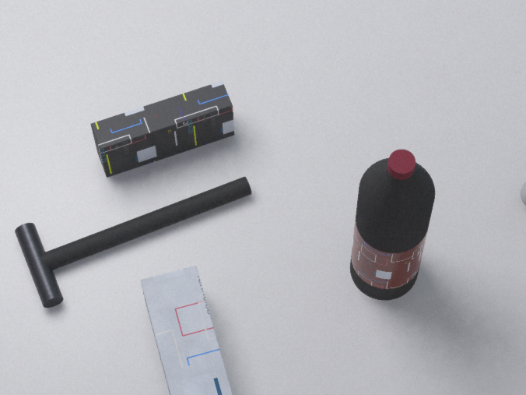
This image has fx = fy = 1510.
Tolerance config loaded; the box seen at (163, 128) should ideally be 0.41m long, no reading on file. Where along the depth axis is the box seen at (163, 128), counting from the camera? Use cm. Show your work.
Actual span ≈ 18.0 cm
Edges: (97, 150), (232, 106)
Span in pixels = sqrt((232 - 97)^2 + (150 - 106)^2) = 142 px
Distance = focal length * actual span / span in pixels = 1510 * 18.0 / 142 = 191.4 cm
